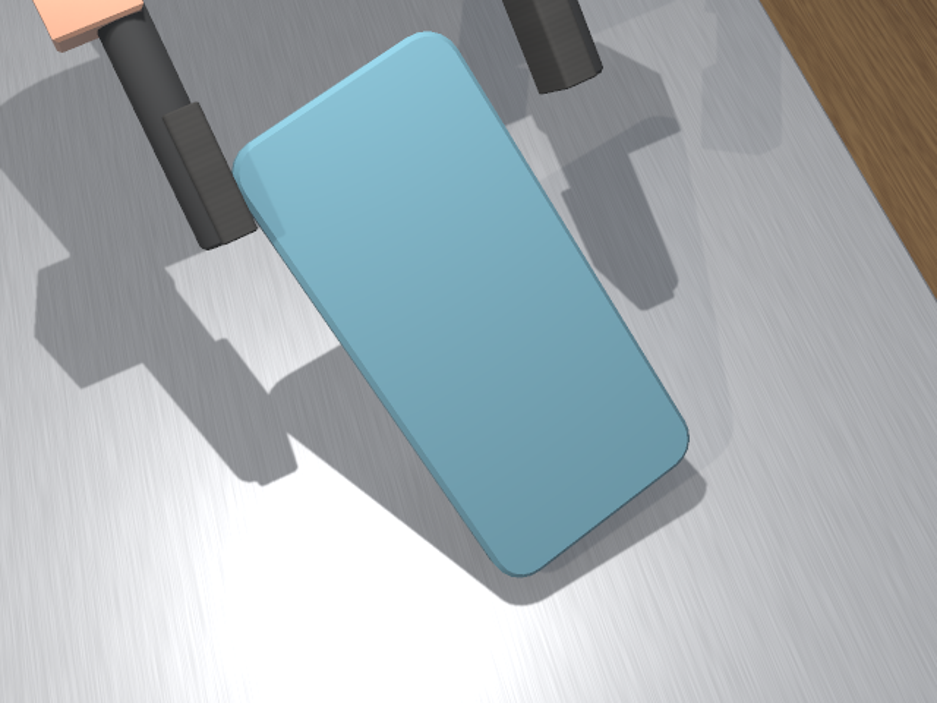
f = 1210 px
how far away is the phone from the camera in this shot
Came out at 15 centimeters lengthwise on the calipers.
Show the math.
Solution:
Real size = 15.0 cm (as stated)
Opposite edges: (327, 91), (610, 516)
Apparent size = √((610 - 327)² + (516 - 91)²) = 511 px
Depth = focal length × real size / apparent size = 1210 × 15.0 / 511 = 35.5 cm
